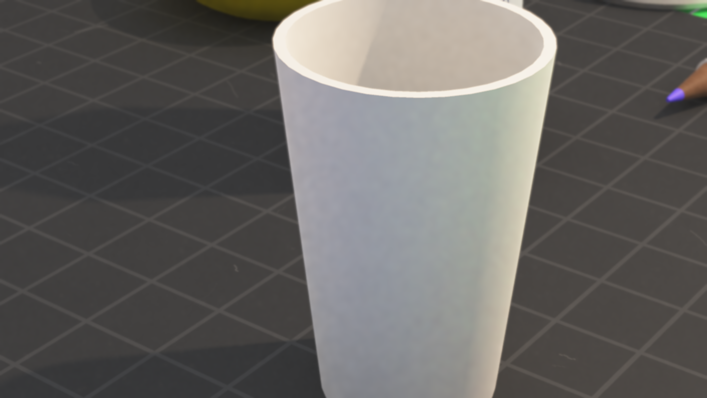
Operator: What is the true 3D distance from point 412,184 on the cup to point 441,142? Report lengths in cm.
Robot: 1.3
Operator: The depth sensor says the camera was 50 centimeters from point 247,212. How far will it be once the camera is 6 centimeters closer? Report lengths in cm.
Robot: 44
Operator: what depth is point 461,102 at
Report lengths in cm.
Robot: 33.8
